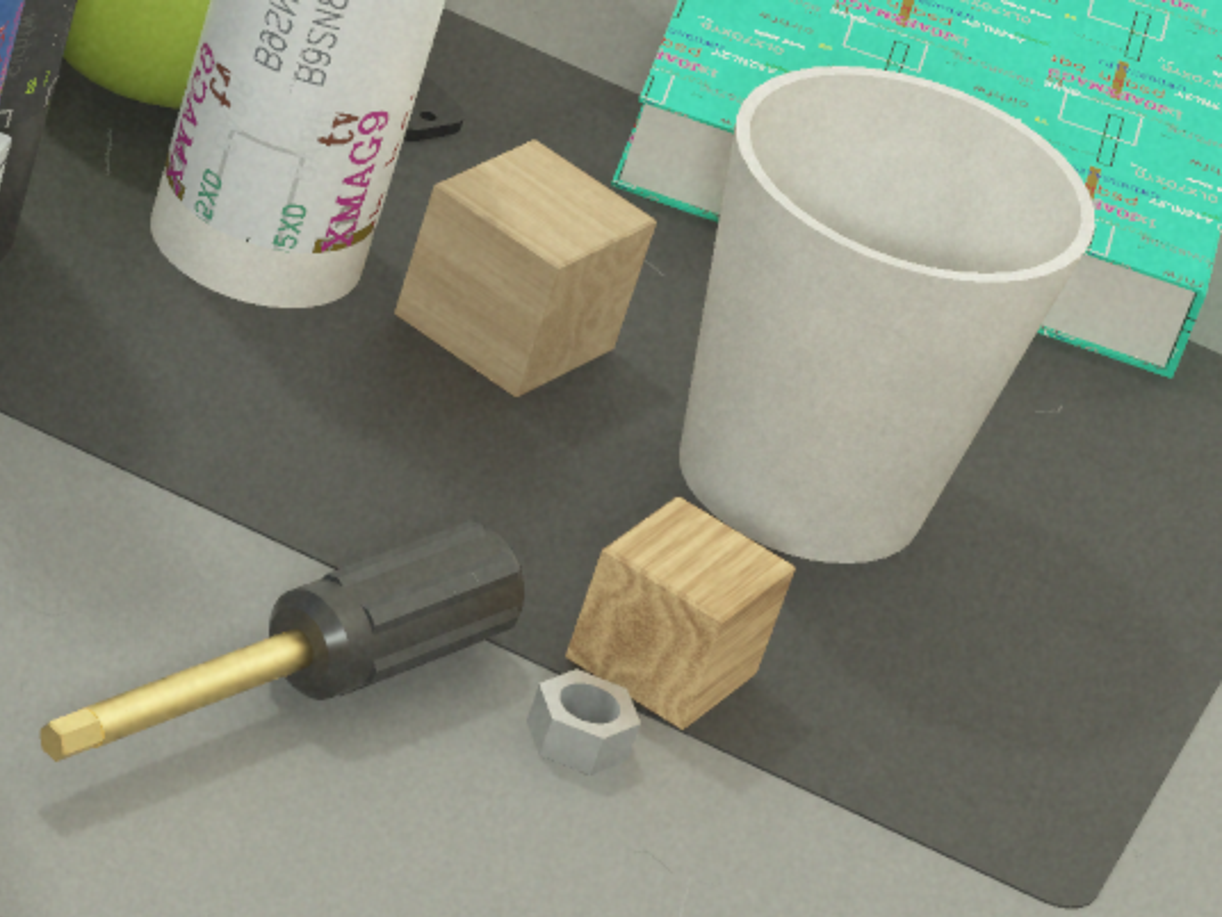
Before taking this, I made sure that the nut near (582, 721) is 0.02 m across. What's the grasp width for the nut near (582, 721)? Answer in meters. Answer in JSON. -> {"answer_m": 0.02}
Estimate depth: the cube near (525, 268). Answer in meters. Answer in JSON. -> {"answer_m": 1.23}
